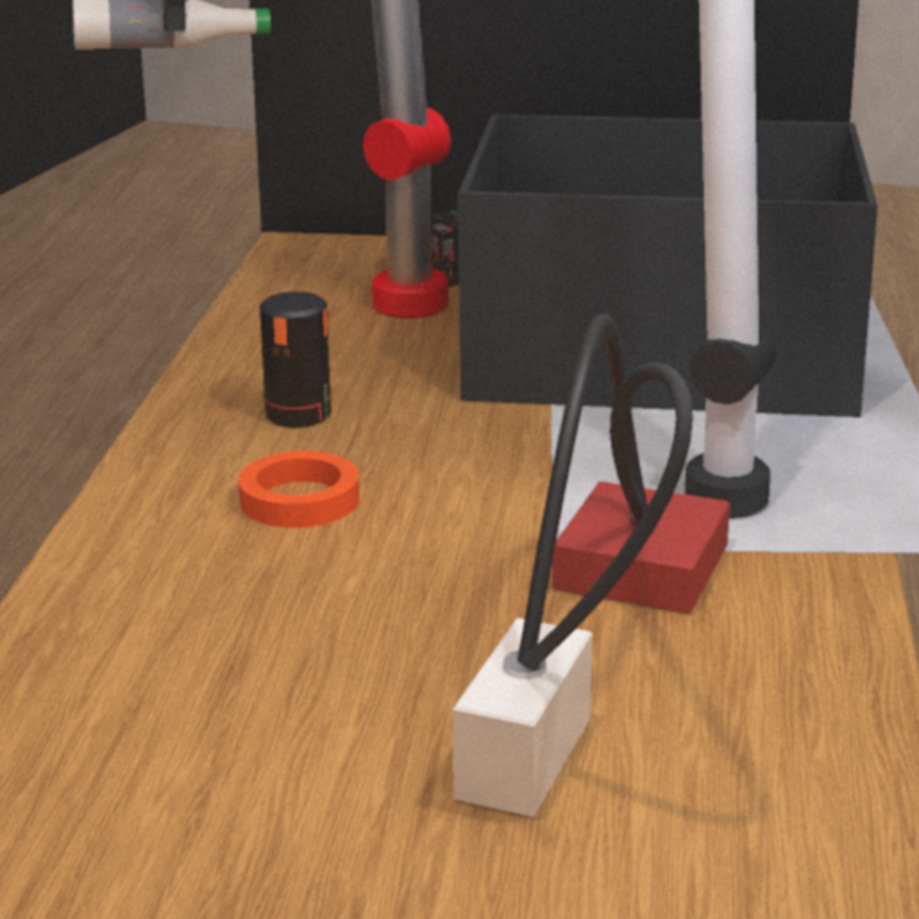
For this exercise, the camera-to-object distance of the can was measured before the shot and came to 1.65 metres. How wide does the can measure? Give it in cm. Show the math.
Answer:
Depth = 165.0 cm (given)
Edge pixels: (262, 361), (327, 357)
Apparent size = √((327 - 262)² + (361 - 357)²) = 65 px
Focal length ≈ 1830 px
Real size = depth × apparent size / focal length = 165.0 × 65 / 1830 = 5.9 cm
